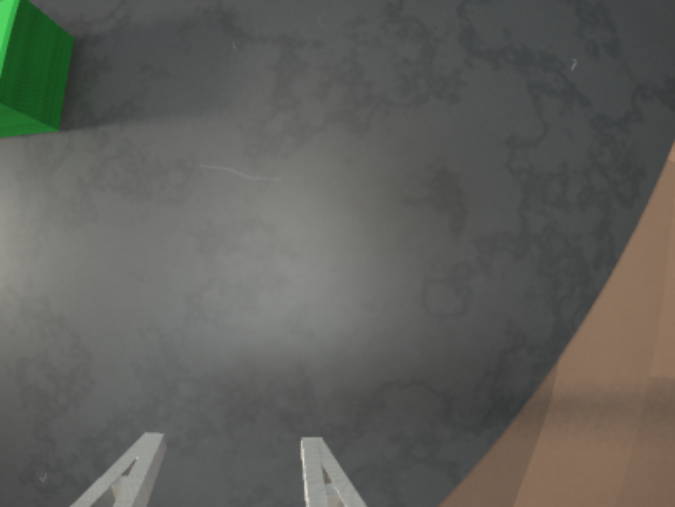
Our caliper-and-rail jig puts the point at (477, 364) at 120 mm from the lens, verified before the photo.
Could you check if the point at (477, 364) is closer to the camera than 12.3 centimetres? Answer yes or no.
yes
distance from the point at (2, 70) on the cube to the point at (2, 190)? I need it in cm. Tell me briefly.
Straight line: 5.1 centimetres.
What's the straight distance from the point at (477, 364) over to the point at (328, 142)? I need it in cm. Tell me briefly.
7.5 centimetres
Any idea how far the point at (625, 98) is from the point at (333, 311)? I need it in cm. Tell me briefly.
Straight line: 11.6 centimetres.
